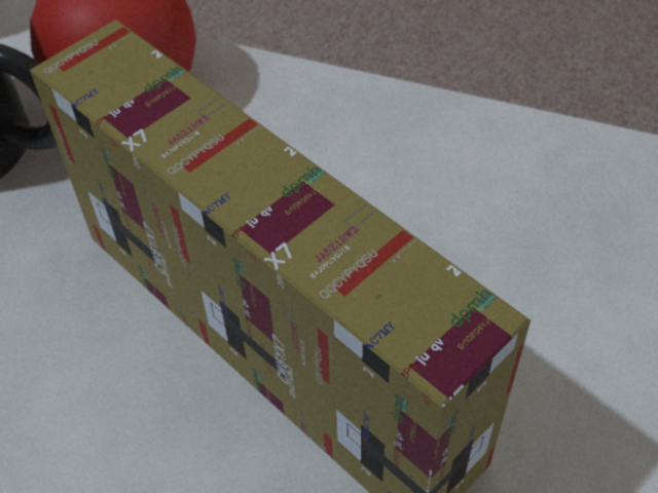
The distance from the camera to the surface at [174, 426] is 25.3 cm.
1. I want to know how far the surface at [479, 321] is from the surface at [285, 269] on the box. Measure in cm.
4.2 cm
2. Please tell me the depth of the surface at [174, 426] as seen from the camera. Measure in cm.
25.3 cm
